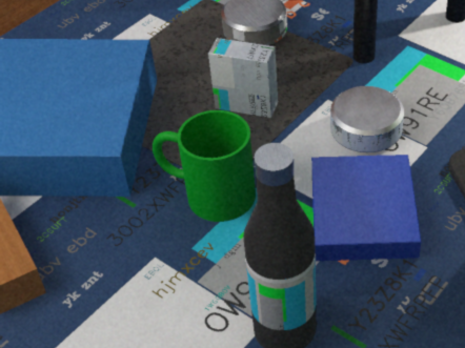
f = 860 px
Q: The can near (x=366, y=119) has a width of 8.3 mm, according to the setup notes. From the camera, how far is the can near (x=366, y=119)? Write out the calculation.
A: 8.3 mm can't be right, so I'll go by the picture.
True size ~ 8.3 cm
Endpoints: (330, 119), (403, 119)
Size in pixels = 403 - 330 = 73 px
Depth = focal length * true size / size in pixels = 860 * 8.3 / 73 = 97.8 cm
